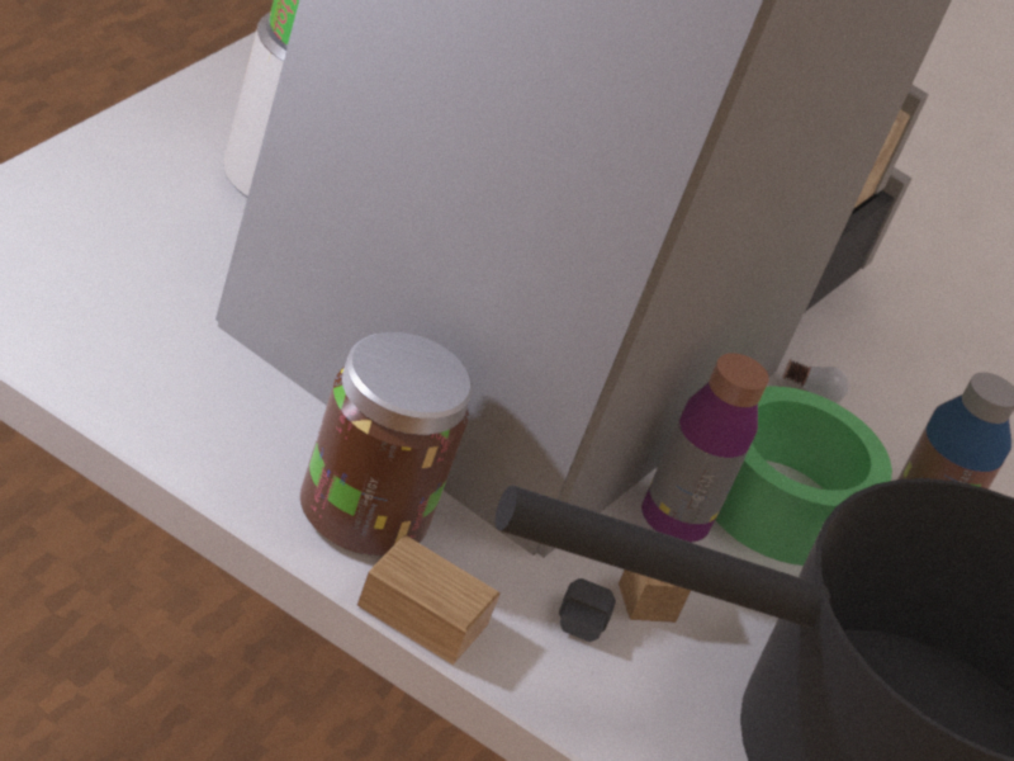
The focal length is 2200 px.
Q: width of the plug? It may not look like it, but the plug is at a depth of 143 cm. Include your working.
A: Distance from the camera ≈ 143.0 cm (your figure)
Opposite edges: (563, 601), (609, 619)
Size in the image = √((609 - 563)² + (619 - 601)²) = 49 px
True size = distance from the camera × size in the image / focal length = 143.0 × 49 / 2200 = 3.2 cm
